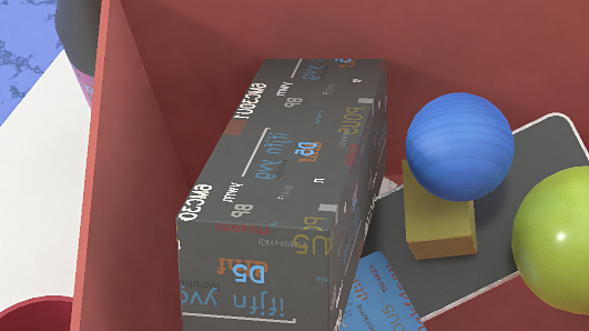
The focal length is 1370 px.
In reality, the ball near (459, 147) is 55mm wide.
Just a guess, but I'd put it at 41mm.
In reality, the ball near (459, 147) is 55mm wide.
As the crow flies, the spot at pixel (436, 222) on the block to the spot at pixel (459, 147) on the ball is 61mm.
